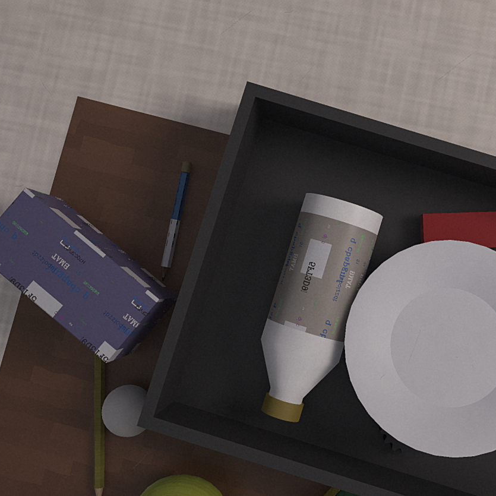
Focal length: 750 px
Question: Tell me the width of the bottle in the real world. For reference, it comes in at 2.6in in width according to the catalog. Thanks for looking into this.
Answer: 2.6in.

